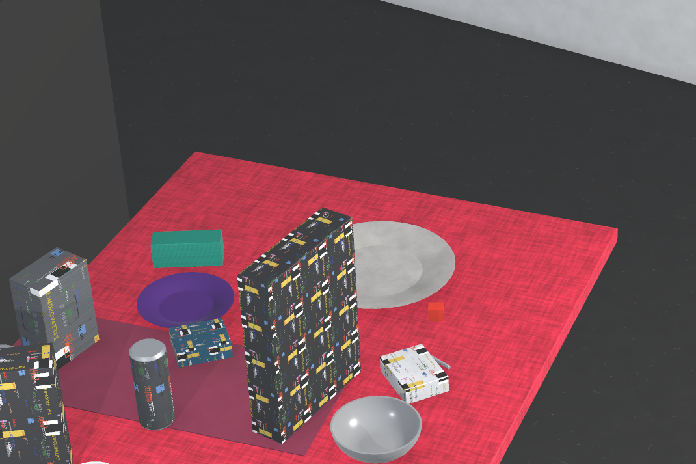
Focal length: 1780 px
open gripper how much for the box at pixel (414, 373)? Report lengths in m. 0.08
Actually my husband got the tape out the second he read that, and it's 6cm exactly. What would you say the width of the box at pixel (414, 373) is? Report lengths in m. 0.06
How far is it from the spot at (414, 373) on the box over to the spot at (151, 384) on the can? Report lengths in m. 0.3
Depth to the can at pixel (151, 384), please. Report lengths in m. 1.95
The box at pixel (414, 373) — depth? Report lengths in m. 2.02
